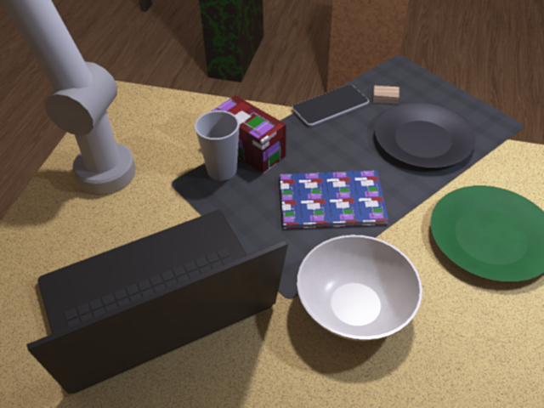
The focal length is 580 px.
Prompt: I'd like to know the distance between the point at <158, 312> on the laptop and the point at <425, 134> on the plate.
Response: 0.67 m

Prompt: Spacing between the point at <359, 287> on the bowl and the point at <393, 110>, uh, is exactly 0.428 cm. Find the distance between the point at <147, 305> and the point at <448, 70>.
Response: 2.389 m

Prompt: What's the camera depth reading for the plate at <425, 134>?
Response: 1.128 m

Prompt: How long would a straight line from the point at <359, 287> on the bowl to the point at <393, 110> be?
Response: That 0.428 cm doesn't fit this picture. I'd estimate 0.428 m.

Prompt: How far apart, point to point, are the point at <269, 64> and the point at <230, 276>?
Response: 2.2 m

